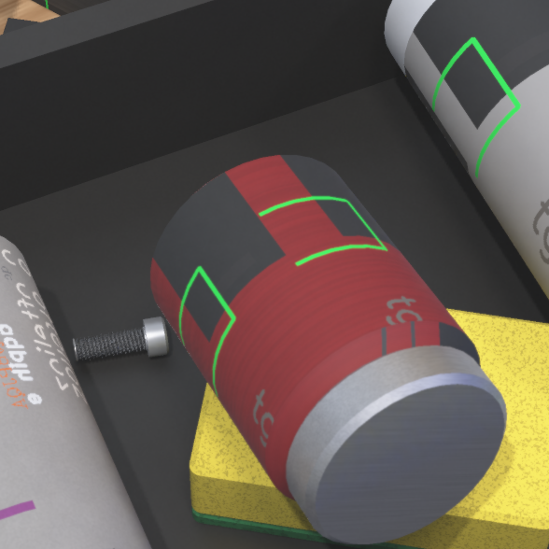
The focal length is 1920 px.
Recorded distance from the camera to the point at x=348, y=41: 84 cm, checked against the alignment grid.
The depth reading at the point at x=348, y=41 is 84 cm.
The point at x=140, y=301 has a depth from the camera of 81 cm.
